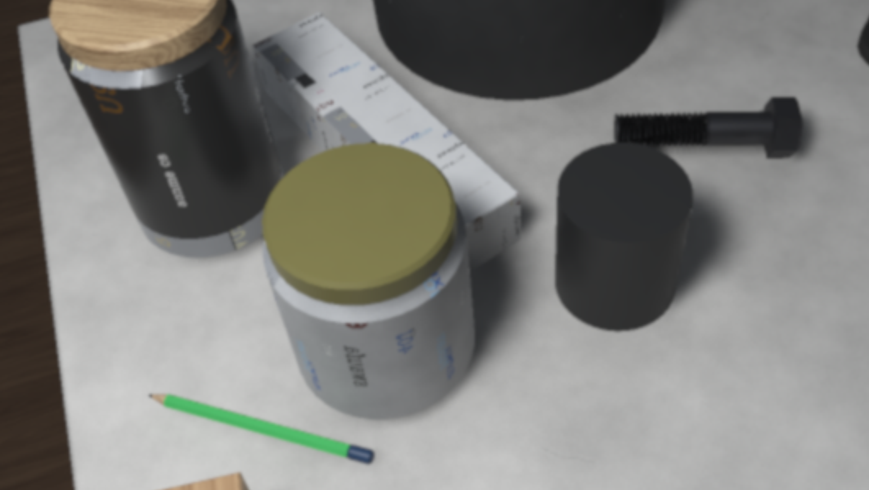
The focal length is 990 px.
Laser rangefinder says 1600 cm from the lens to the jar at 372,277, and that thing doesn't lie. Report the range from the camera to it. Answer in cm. Roughly 39.1 cm. The 1600 cm figure must have the wrong number or unit.
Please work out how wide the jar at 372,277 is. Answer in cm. 8.3 cm
